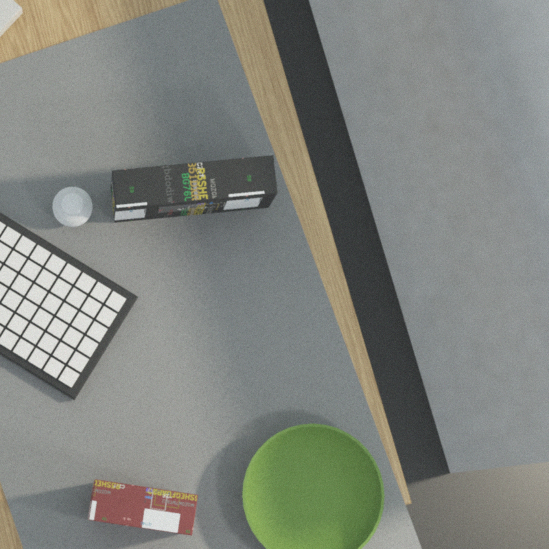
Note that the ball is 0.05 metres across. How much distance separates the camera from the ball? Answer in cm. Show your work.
Actual span ≈ 5.0 cm (from the question)
Edges: (53, 206), (92, 206)
Apparent span = 92 − 53 = 39 px
Focal length ≈ 1720 px
Depth = focal length × actual span / apparent span = 1720 × 5.0 / 39 = 220.5 cm
